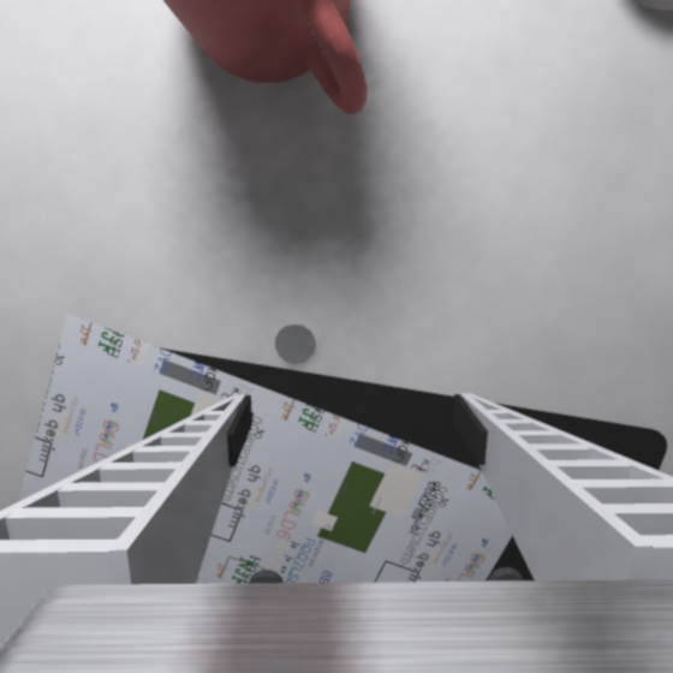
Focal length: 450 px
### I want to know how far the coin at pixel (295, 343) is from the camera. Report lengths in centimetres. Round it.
25 centimetres

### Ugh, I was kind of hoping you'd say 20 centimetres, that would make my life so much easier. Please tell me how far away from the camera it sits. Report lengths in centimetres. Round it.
25 centimetres

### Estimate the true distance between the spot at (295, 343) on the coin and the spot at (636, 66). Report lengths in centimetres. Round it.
22 centimetres

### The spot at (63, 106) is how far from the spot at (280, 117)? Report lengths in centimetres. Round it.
11 centimetres

